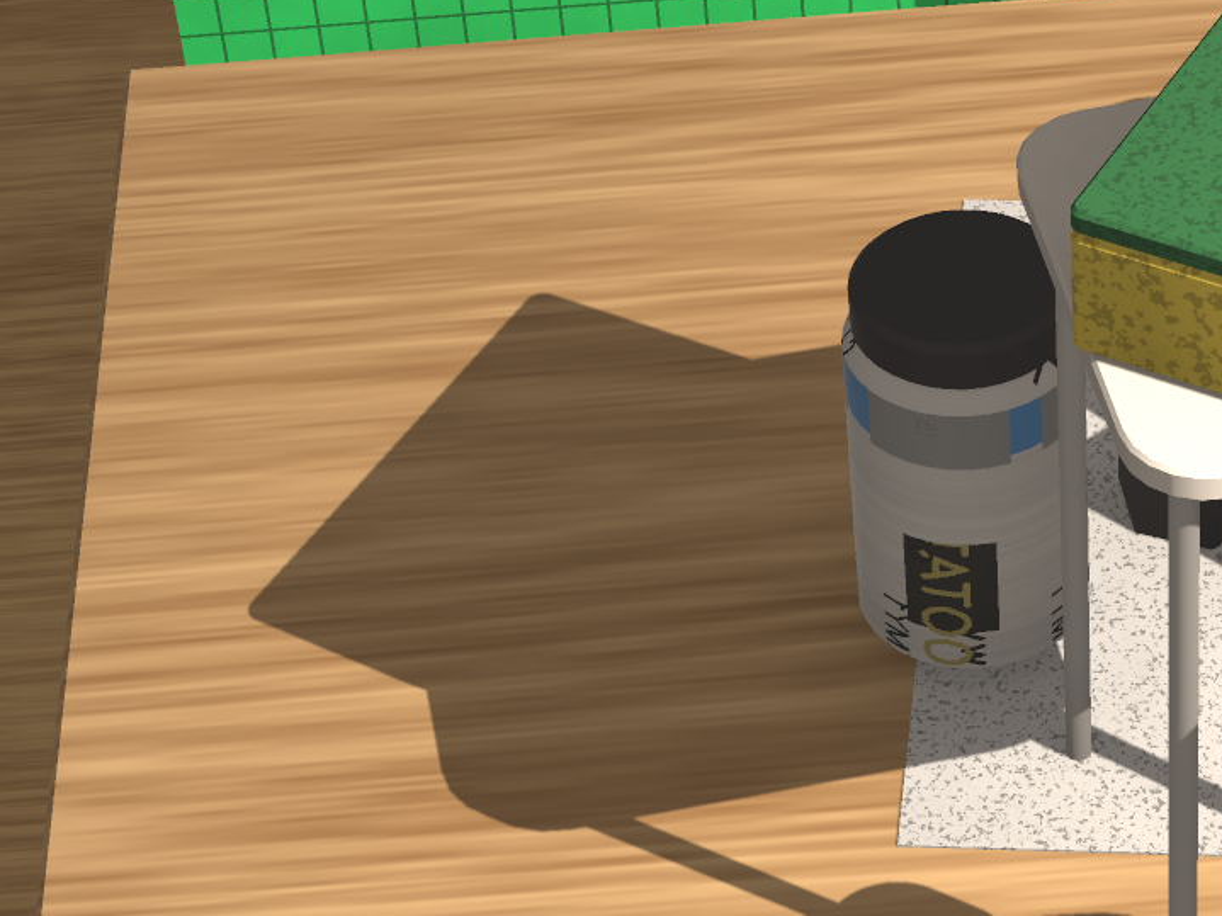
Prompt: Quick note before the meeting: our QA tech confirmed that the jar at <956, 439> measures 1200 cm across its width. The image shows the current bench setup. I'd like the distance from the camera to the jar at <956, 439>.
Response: 107 cm.

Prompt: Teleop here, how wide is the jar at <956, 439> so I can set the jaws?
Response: About 5.5 cm, going by the photo. Is 1200 cm a typo?

